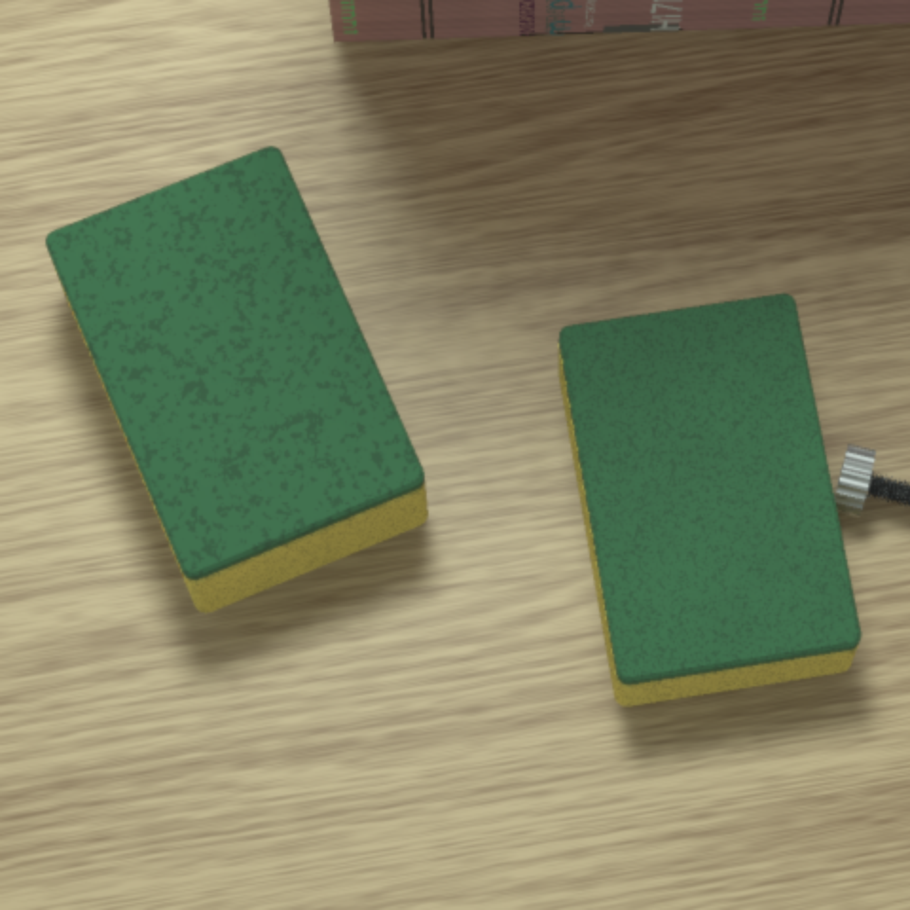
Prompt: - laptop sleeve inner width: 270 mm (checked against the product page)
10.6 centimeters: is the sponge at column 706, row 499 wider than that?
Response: No.

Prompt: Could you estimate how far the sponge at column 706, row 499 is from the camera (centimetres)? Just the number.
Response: 86.6

